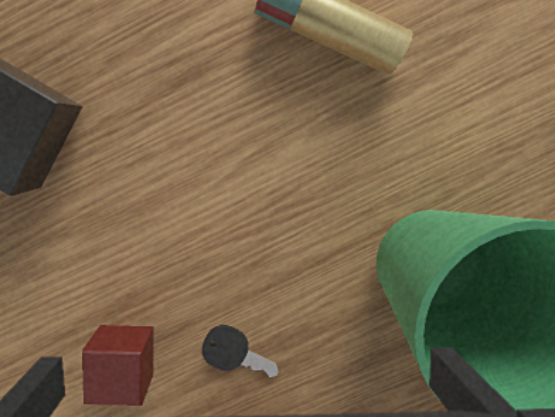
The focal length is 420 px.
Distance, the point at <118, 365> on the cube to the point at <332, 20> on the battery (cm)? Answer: 18.8
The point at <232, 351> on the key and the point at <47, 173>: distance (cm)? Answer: 13.5
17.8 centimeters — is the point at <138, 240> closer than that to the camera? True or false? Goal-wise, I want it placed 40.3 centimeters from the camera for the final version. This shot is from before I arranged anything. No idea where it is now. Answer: False
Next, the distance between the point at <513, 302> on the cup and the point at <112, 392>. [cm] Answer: 19.6
